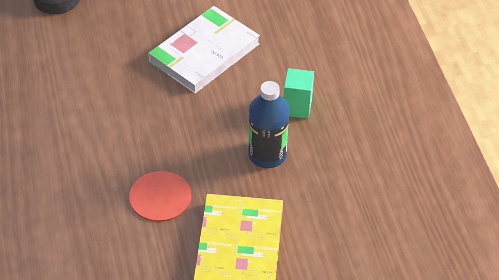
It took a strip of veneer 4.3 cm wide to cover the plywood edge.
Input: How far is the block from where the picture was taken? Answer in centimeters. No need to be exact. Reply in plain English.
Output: I'd say 188 cm.
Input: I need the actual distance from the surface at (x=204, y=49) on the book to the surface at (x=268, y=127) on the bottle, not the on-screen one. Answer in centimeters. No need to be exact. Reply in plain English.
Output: Just about 29 cm.
